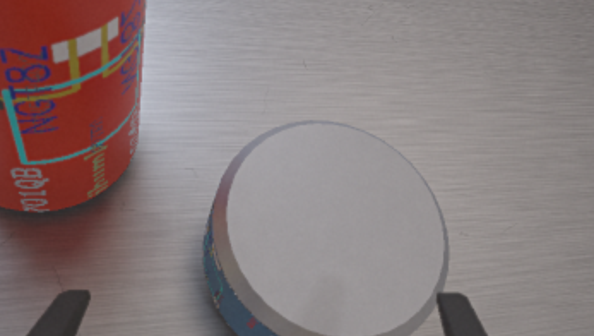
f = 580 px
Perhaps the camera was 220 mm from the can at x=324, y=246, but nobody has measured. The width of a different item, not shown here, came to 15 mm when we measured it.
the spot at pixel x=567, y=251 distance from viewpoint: 260 mm
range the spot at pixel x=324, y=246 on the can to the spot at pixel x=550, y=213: 132 mm
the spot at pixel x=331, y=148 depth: 211 mm
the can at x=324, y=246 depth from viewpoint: 192 mm
